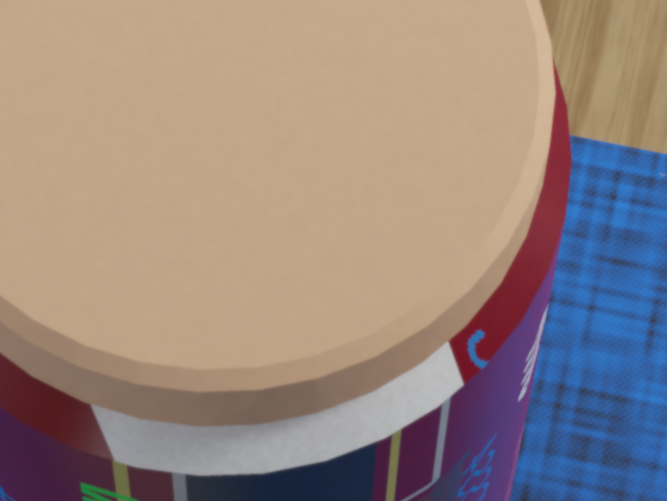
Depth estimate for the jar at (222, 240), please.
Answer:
Measured from the camera, the jar at (222, 240) is 36.9 centimeters away.
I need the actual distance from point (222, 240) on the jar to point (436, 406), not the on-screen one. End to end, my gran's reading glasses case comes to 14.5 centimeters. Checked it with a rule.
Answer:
A straight line from point (222, 240) on the jar to point (436, 406) would be 3.5 centimeters long.
